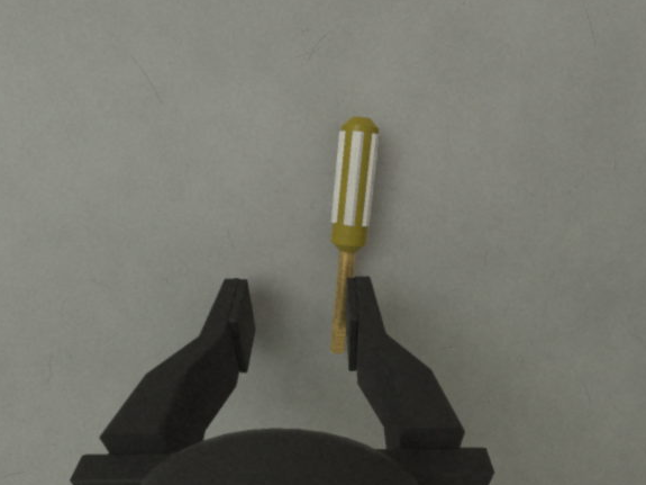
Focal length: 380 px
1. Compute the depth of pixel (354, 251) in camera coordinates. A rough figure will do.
5 inches
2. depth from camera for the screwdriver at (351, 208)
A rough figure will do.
5 inches
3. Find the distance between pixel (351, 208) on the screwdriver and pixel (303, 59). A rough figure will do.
2 inches
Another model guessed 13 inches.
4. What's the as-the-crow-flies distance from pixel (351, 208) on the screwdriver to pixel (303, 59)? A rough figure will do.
2 inches
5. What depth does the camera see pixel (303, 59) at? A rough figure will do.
5 inches
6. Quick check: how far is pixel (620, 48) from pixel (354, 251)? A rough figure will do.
5 inches
